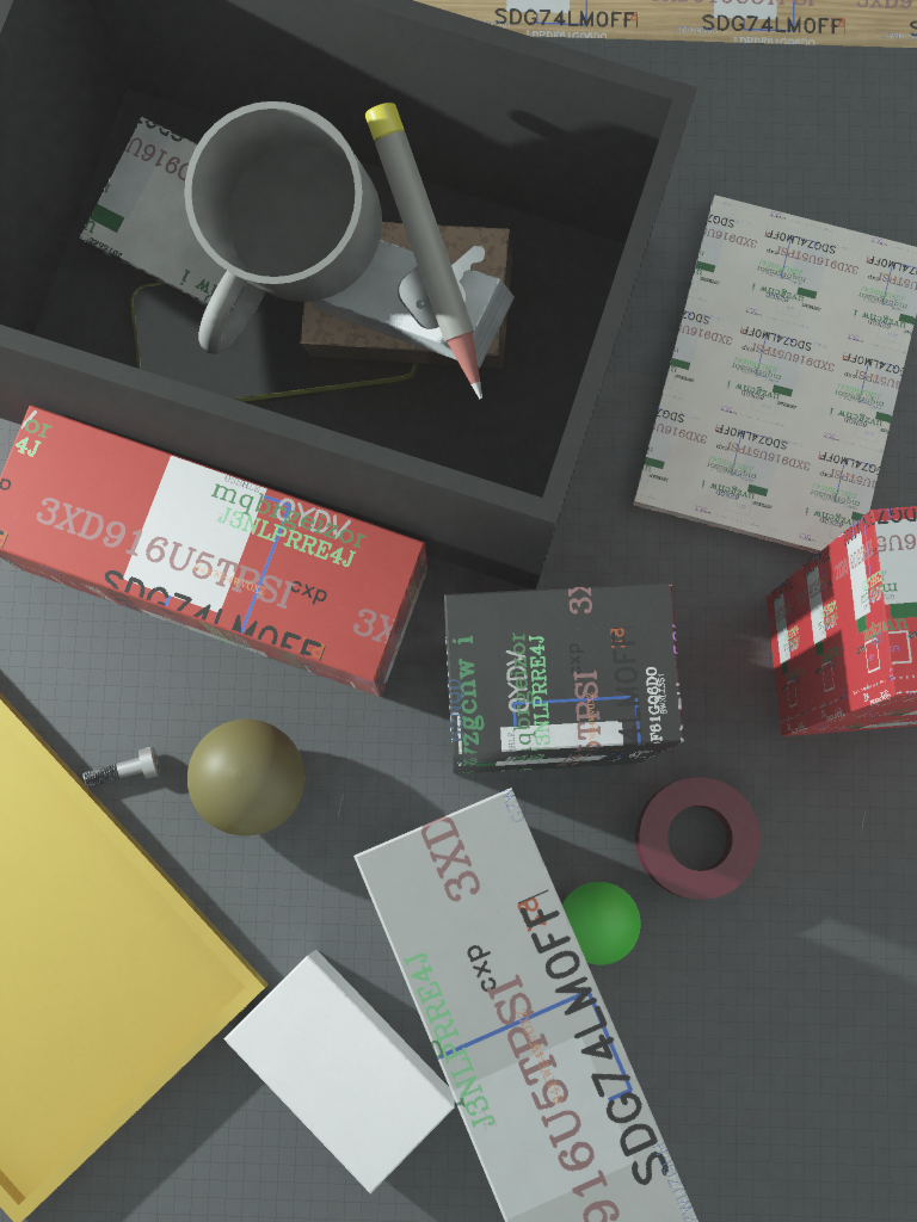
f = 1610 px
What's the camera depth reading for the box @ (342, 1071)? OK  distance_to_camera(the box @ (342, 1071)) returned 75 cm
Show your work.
Depth = 75.0 cm (as stated)
Answer: 75.0 cm
